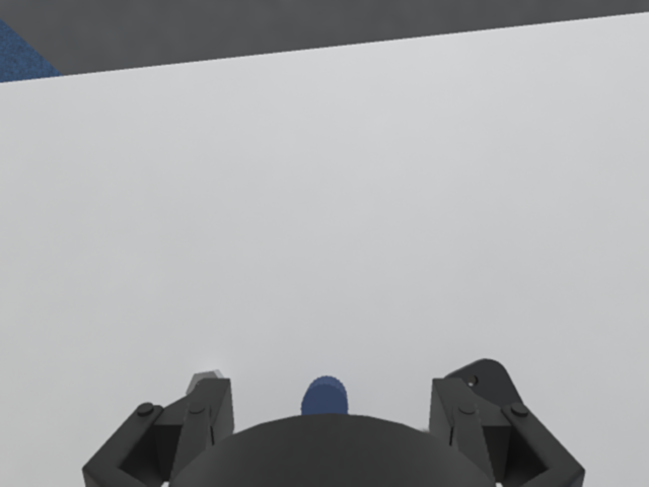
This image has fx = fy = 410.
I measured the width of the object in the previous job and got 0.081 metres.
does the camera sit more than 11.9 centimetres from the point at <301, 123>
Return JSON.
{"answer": true}

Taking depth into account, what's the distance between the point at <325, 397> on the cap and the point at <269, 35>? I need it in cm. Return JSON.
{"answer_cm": 44.6}

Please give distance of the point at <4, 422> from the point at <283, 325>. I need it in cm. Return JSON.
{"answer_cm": 11.3}

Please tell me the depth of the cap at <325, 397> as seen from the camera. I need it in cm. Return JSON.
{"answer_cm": 13.4}

